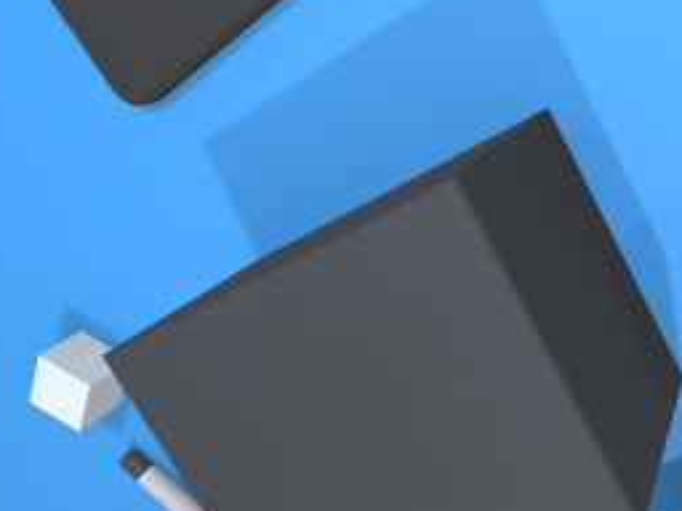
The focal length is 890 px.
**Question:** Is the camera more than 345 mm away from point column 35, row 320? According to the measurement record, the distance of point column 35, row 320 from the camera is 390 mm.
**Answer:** Yes

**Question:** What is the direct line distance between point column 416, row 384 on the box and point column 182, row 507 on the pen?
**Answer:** Around 198 mm

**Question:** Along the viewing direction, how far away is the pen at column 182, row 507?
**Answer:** Around 378 mm

